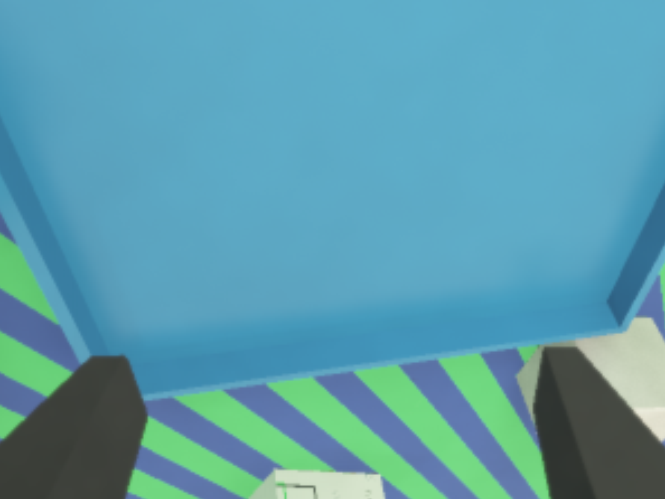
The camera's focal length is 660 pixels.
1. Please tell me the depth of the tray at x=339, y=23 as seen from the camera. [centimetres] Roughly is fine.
Around 17 cm.
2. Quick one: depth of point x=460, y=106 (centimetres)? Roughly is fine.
Around 19 cm.
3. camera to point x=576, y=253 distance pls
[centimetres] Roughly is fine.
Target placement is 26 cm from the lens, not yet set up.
Around 25 cm.
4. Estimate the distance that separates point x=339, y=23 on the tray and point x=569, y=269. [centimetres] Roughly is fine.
Around 15 cm.
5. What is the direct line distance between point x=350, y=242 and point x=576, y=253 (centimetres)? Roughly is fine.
Around 9 cm.
